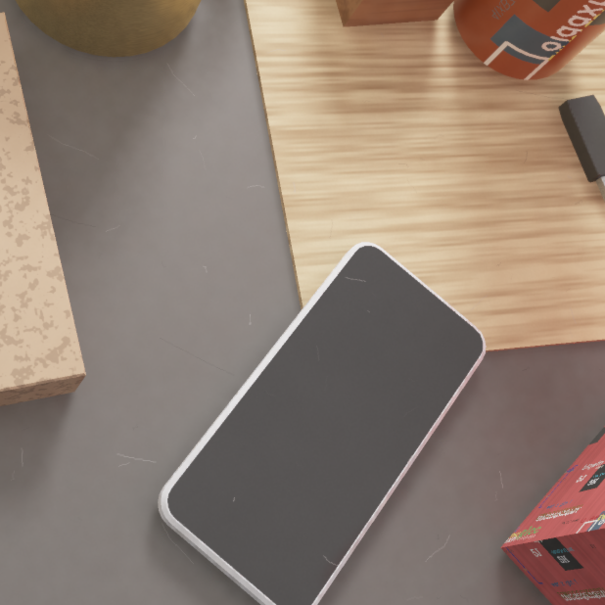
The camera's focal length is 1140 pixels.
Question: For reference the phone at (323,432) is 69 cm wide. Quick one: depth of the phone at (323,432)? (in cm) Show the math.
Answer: 69 cm can't be right, so I'll go by the picture.
Actual size ≈ 6.9 cm
Endpoints: (253, 373), (397, 486)
Apparent size = √((397 - 253)² + (486 - 373)²) = 183 px
Depth = focal length × actual size / apparent size = 1140 × 6.9 / 183 = 43.0 cm
